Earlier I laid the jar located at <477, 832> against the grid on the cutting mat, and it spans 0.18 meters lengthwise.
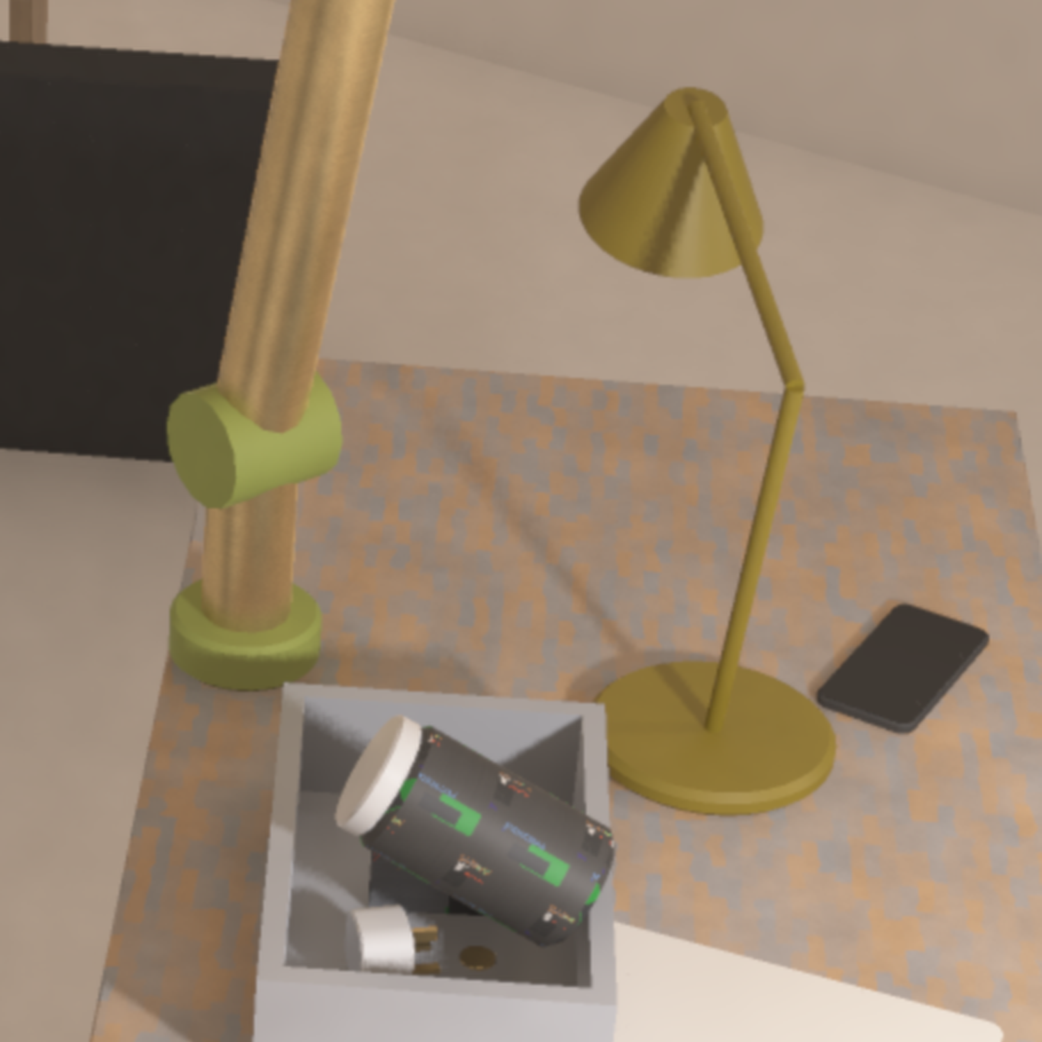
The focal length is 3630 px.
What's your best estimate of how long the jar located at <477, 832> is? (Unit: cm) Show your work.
Real size = 18.0 cm, as given
No estimate is needed, so the answer is 18.0 cm.
